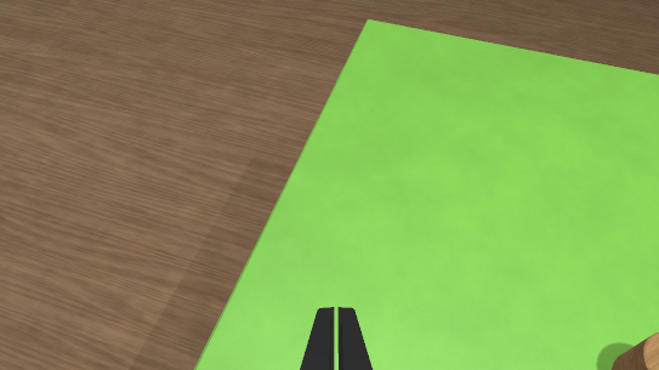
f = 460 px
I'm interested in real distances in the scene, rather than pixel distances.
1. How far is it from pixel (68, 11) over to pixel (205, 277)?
around 1252 millimeters
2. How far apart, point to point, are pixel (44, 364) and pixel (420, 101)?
around 933 millimeters
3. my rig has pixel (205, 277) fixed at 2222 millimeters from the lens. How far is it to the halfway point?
1111 millimeters
